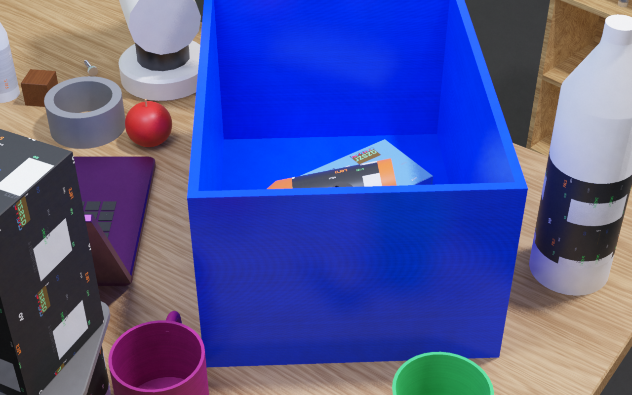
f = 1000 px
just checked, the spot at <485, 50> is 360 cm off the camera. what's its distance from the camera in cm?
360 centimetres

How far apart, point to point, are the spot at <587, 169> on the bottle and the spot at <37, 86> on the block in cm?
85.2 centimetres

